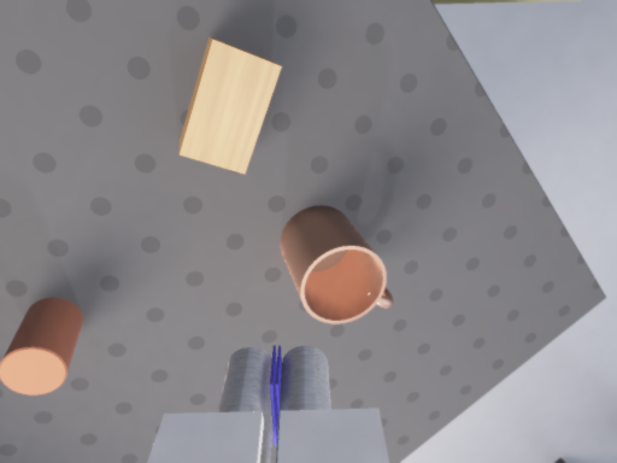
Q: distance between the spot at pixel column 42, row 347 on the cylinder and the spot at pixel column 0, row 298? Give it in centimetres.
about 8.6cm
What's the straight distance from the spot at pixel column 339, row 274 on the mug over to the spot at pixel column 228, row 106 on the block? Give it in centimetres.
about 19.5cm
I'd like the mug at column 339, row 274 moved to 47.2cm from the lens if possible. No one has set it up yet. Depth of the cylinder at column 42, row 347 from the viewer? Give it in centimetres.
about 35.3cm
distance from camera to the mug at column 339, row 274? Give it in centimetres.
about 45.1cm
